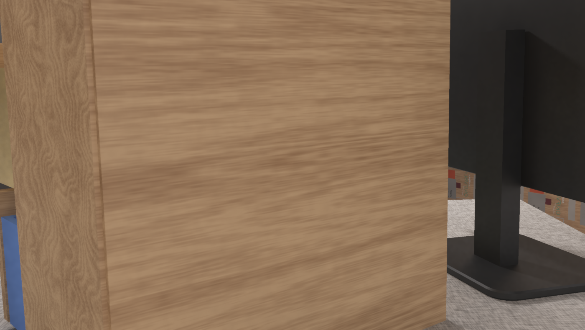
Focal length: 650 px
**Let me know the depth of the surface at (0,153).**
589 millimeters

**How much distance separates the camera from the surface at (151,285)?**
422 millimeters

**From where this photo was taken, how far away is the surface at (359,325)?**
552 millimeters

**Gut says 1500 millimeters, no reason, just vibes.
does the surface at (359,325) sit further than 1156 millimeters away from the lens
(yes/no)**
no

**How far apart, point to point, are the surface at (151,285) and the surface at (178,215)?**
48 millimeters

